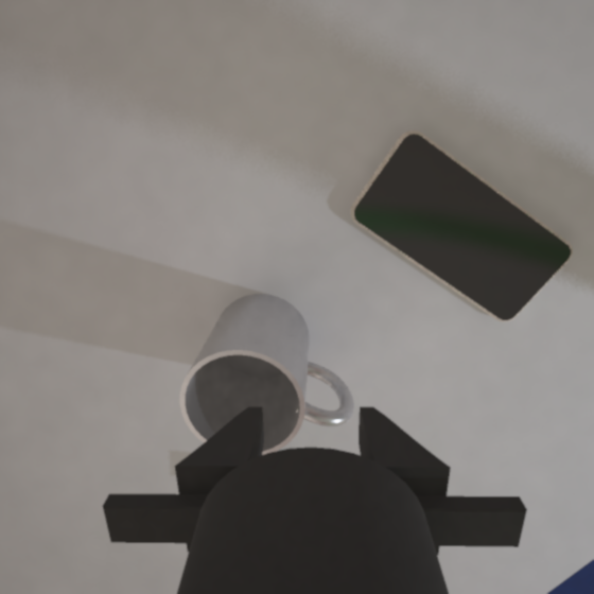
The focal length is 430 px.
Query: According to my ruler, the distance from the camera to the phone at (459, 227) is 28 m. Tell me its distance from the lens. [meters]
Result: Roughly 0.291 m. The 28 m figure must have the wrong number or unit.
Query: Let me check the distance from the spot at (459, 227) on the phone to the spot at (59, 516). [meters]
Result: Estimated: 0.446 m.
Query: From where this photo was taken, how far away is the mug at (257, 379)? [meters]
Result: The depth is 0.343 m.
